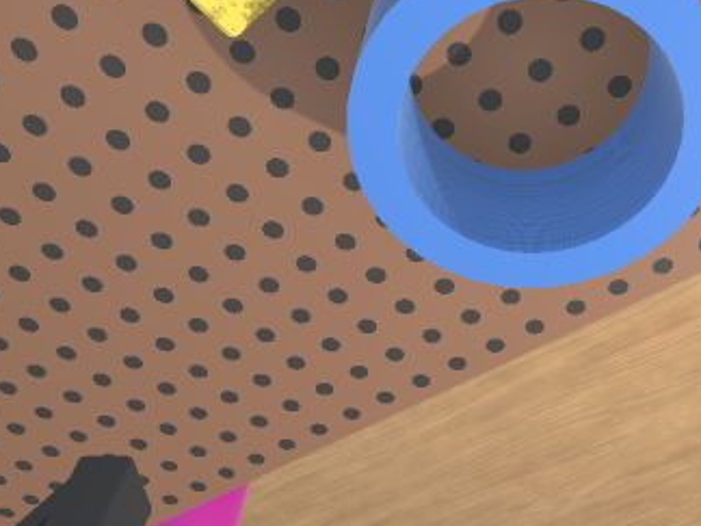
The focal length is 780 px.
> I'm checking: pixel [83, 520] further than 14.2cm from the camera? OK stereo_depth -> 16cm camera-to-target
Yes
